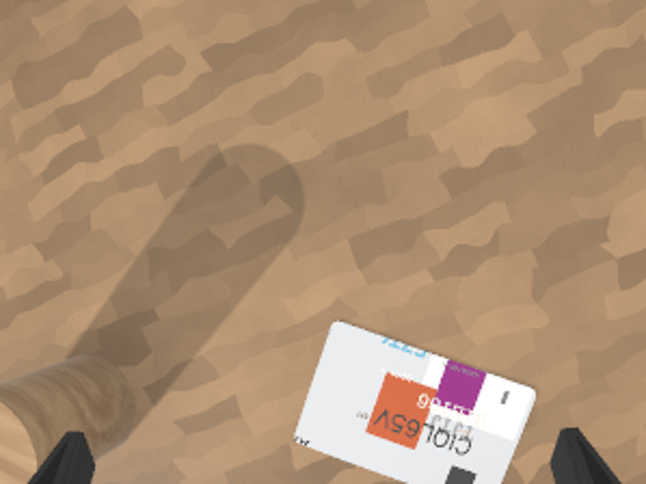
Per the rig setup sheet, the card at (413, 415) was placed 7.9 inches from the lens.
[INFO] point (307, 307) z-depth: 8.1 inches
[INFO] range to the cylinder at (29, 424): 6.3 inches
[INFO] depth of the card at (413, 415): 7.9 inches
